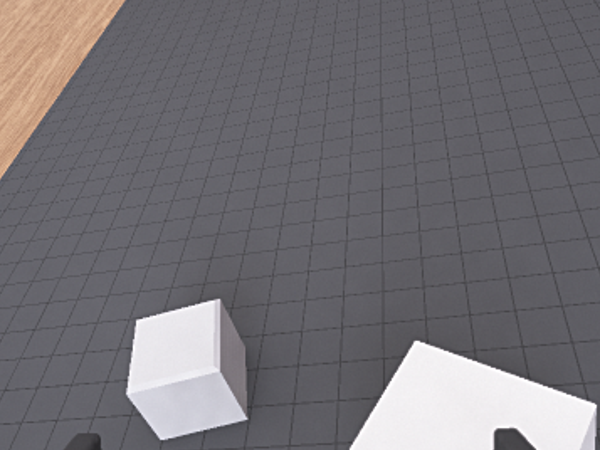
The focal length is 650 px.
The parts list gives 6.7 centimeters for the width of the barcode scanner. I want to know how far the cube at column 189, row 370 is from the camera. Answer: 17.6 centimeters.
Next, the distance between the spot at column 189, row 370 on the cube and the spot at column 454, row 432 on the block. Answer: 7.1 centimeters.
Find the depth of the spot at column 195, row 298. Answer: 23.6 centimeters.
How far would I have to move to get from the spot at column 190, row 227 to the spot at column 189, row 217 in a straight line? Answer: 0.7 centimeters.
